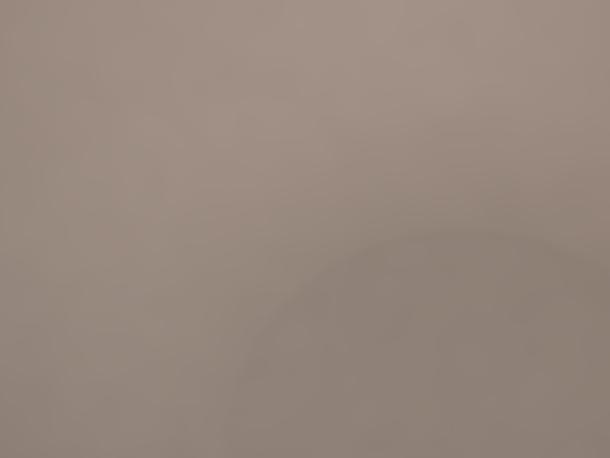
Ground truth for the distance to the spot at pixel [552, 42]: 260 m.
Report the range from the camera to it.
Roughly 259 mm. The 260 m figure must have the wrong number or unit.
